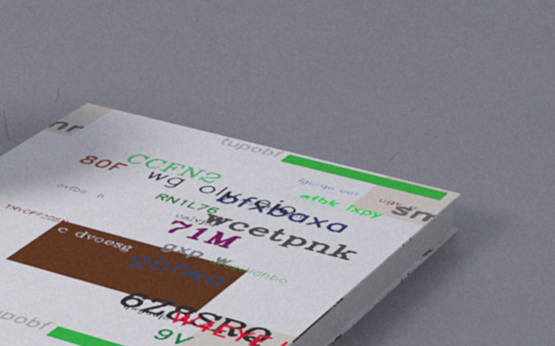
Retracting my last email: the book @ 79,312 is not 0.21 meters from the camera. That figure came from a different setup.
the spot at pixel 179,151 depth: 0.878 meters.
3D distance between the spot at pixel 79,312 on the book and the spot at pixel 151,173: 0.11 meters.
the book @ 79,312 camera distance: 0.76 meters.
